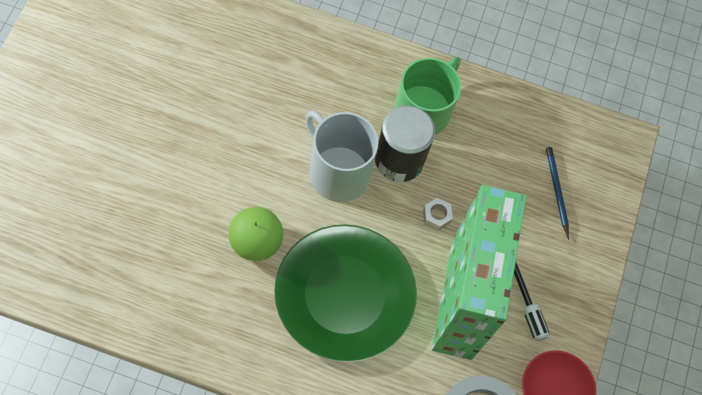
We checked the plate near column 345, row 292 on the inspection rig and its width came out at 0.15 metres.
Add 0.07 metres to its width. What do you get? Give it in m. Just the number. 0.22
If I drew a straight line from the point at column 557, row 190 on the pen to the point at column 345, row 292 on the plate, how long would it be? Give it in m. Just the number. 0.27
